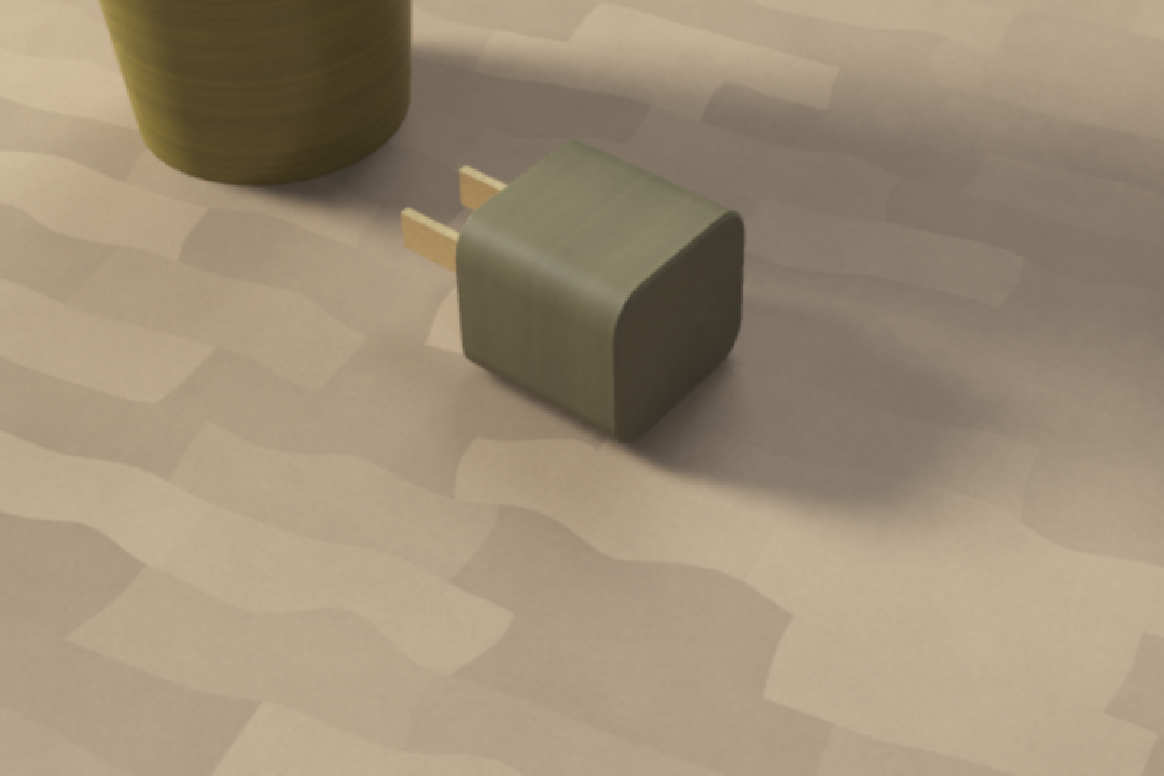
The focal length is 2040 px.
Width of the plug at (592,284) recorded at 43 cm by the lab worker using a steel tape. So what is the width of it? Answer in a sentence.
I think there's been a mix-up: it looks like 43 mm, not 43 cm.
